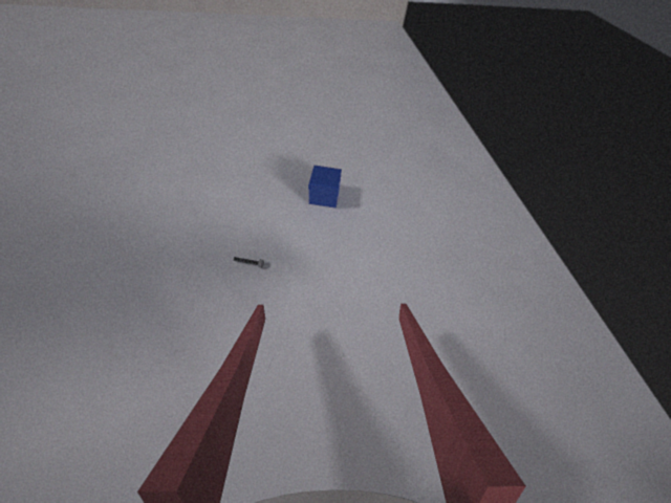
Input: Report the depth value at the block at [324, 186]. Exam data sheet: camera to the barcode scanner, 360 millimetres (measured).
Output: The depth is 266 millimetres.
